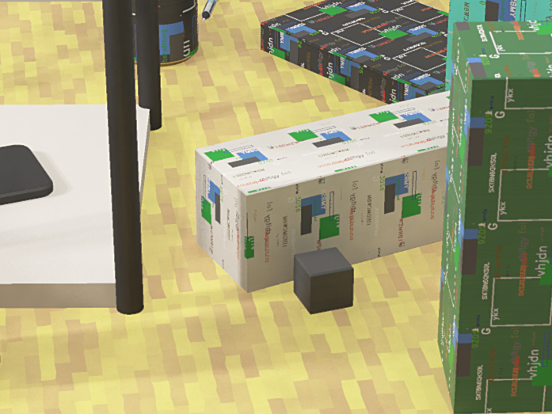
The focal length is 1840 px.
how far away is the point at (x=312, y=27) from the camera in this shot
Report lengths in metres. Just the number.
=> 1.47
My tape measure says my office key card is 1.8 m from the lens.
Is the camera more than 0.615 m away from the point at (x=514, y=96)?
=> yes
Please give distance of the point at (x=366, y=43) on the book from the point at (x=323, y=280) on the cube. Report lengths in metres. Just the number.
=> 0.371
